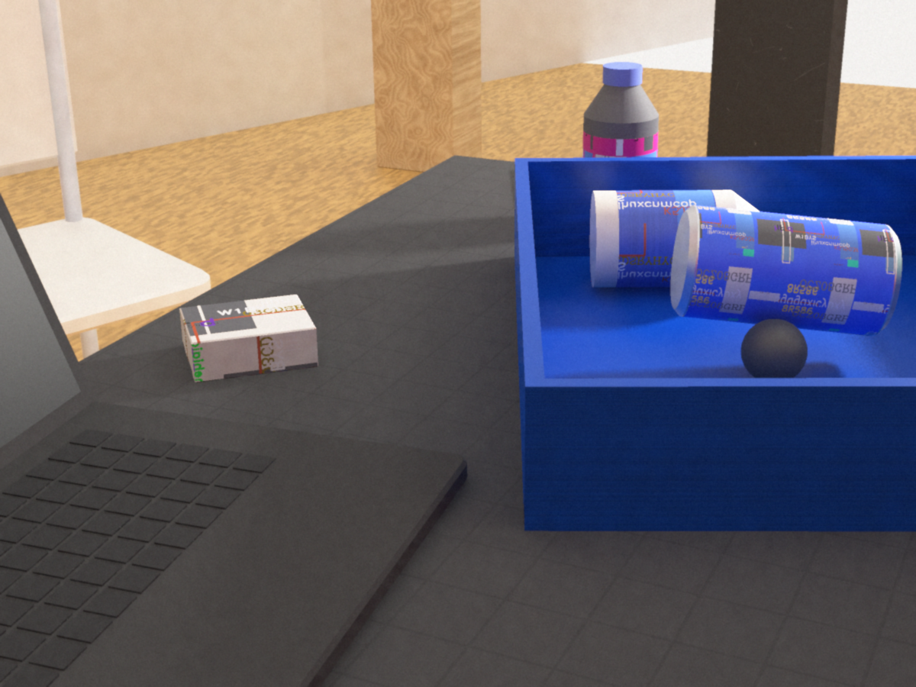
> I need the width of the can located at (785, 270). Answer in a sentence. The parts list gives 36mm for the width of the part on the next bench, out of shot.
The width across the can located at (785, 270) works out to 61mm.
